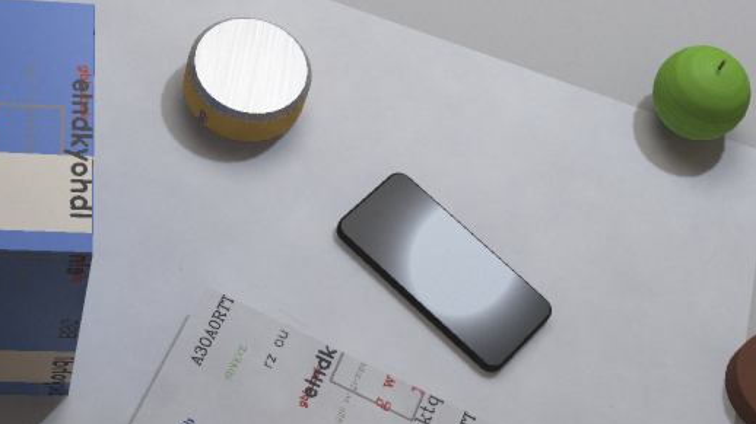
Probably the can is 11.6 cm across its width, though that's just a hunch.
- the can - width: 8.4 cm
